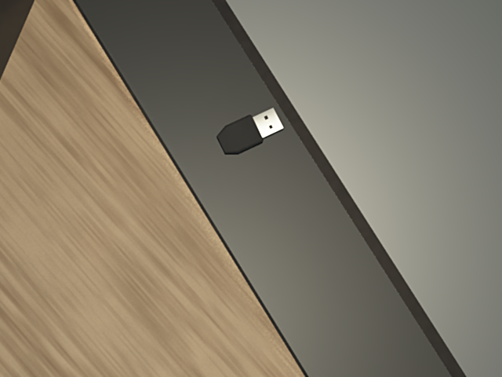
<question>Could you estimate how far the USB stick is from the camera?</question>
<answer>63 centimeters</answer>
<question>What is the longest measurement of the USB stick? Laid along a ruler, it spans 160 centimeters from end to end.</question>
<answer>It looks closer to 3.2 centimeters, so I'd double-check that 160 centimeters.</answer>
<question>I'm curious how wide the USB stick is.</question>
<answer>1.5 centimeters</answer>
